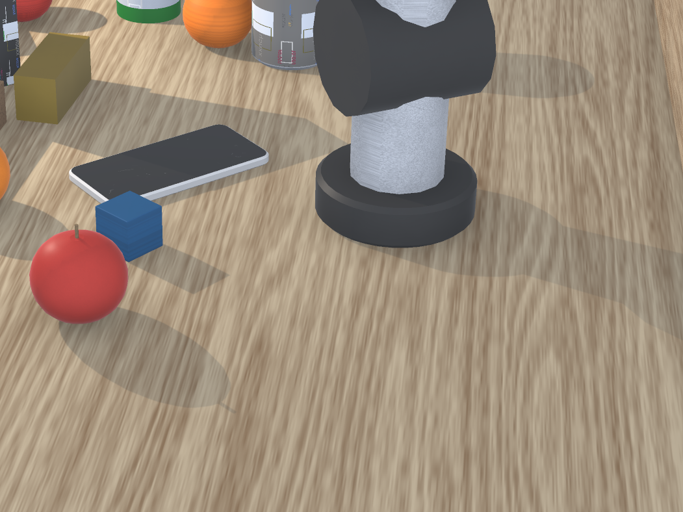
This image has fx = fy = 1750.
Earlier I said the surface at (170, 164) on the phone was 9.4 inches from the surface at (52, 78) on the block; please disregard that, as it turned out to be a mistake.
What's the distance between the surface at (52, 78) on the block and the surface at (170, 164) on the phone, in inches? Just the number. 5.6
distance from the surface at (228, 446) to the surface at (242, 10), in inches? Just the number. 24.6
